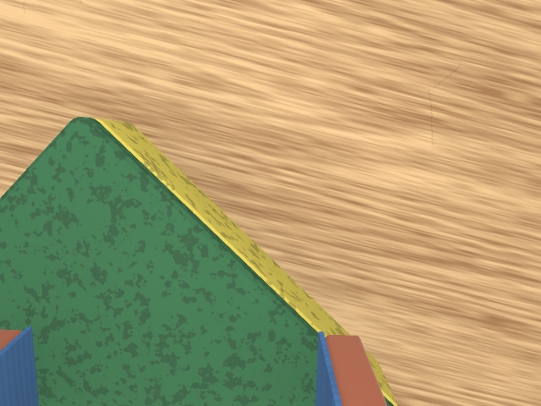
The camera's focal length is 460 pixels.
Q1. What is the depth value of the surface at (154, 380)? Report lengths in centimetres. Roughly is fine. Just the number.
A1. 11

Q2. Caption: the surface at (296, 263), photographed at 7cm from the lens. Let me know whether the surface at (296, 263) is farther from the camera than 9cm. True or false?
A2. false

